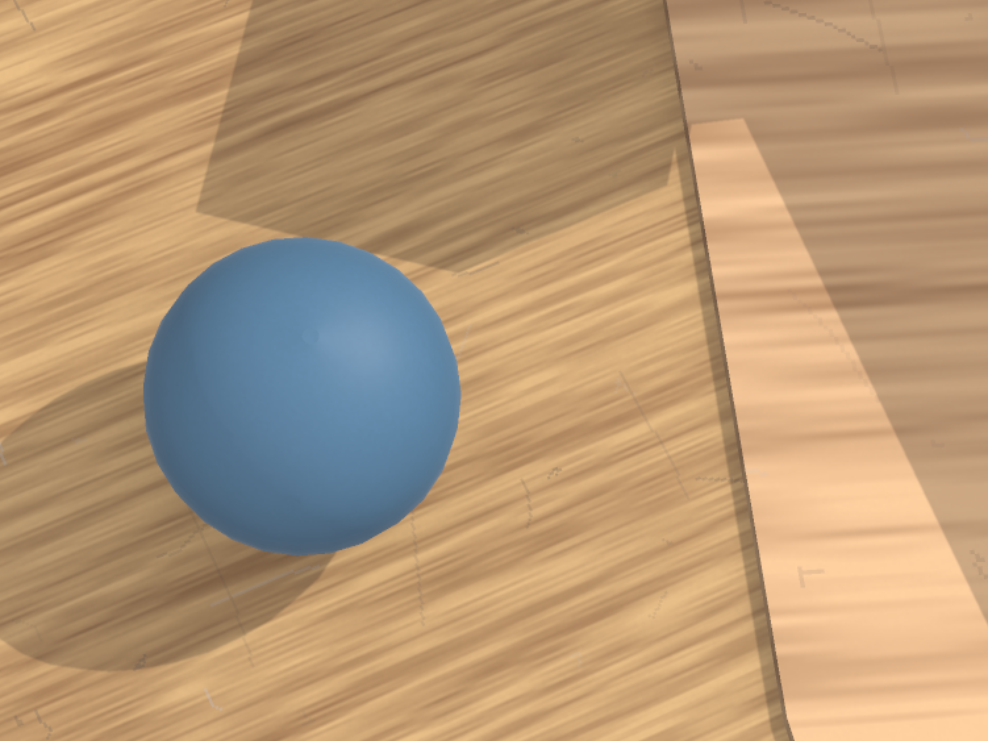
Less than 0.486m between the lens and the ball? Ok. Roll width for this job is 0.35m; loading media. Yes
